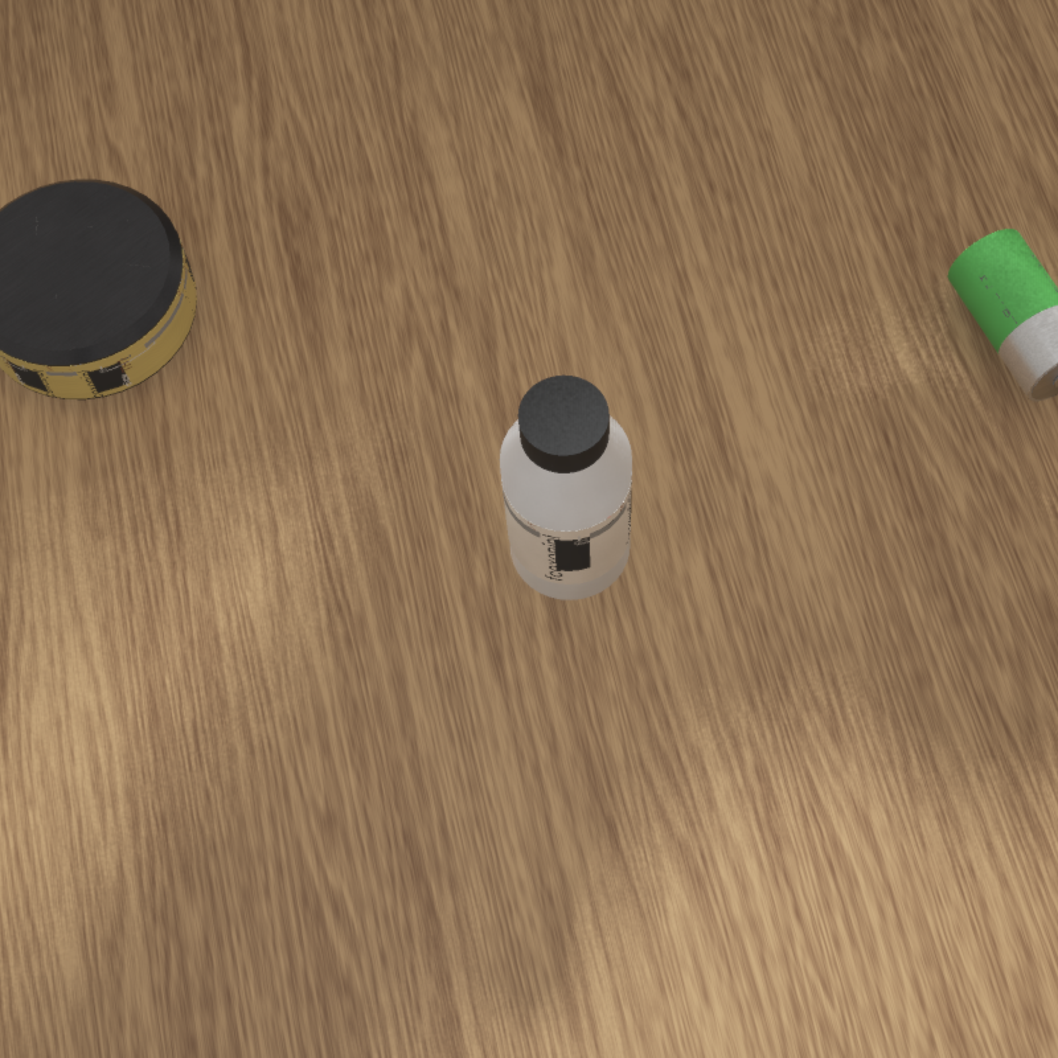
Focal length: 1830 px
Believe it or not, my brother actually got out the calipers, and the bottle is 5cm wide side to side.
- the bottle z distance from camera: 70cm
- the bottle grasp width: 5cm
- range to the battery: 80cm
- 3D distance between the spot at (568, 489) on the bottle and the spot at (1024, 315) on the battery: 24cm
